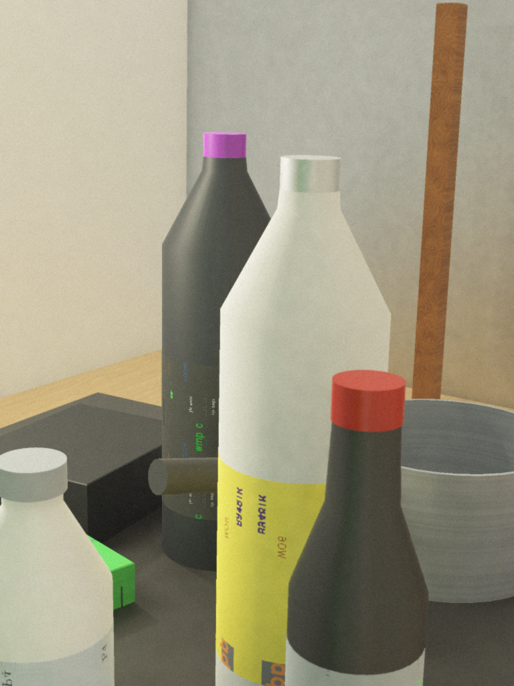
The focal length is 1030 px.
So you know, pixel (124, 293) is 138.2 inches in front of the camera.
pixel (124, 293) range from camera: 138.2 inches
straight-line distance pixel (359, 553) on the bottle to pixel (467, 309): 114.5 inches
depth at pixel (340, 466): 12.5 inches
